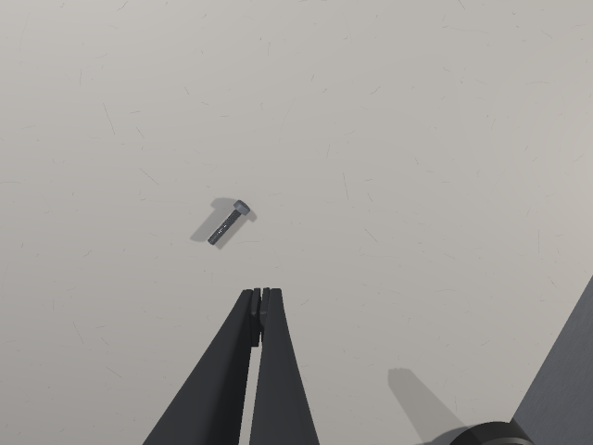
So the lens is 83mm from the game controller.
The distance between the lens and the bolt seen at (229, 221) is 240mm.
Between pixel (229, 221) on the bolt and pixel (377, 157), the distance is 113mm.
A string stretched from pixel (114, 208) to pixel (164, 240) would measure 40mm.
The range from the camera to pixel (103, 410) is 286mm.
